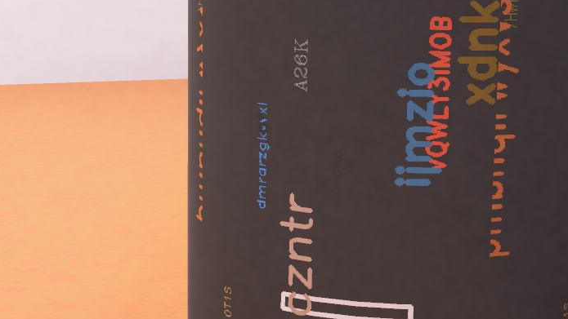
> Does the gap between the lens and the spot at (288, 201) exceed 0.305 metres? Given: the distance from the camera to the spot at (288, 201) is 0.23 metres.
no
